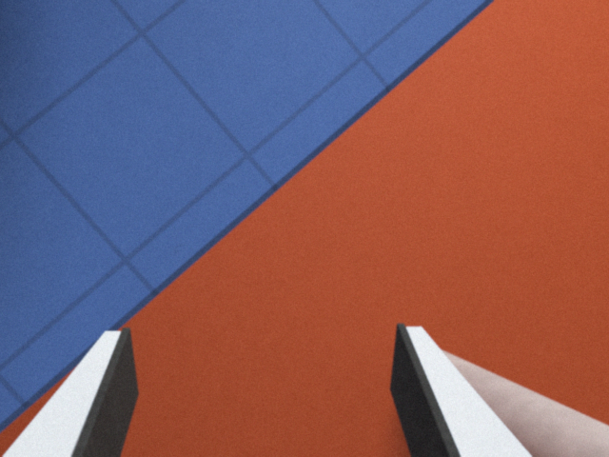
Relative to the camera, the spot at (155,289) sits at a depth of 0.162 metres.
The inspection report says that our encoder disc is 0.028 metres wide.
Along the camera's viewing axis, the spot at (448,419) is 0.066 metres out.
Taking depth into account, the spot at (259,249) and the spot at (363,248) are 0.162 metres apart.
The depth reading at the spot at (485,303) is 0.897 metres.
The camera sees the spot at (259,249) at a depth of 0.836 metres.
